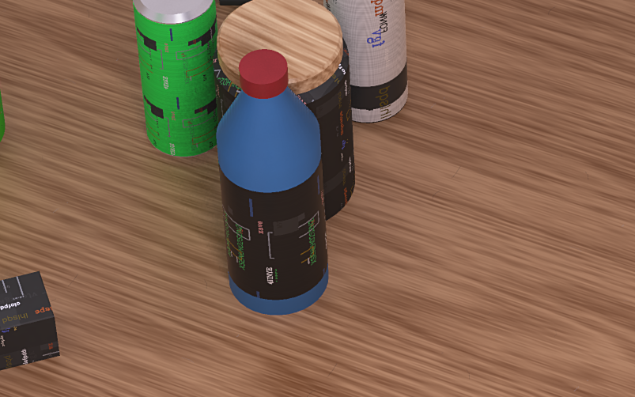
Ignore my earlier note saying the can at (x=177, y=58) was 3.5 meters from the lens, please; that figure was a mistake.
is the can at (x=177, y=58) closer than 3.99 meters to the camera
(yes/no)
Yes.

